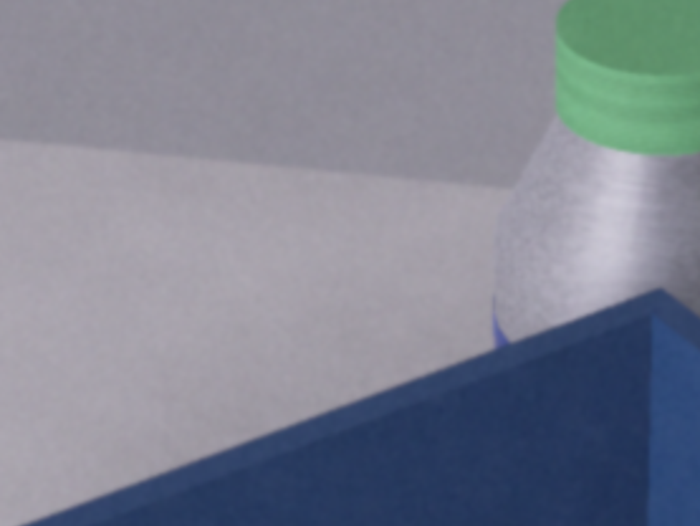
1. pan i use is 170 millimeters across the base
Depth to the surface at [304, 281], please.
676 millimeters.
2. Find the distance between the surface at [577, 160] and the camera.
517 millimeters.
